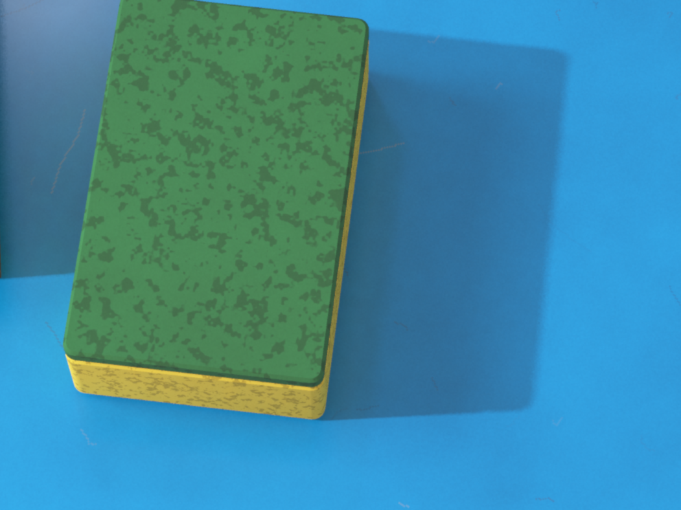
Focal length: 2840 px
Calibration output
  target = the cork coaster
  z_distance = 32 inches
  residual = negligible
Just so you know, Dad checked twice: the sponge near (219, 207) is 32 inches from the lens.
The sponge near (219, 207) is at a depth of 32 inches.
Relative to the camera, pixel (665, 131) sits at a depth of 33.9 inches.
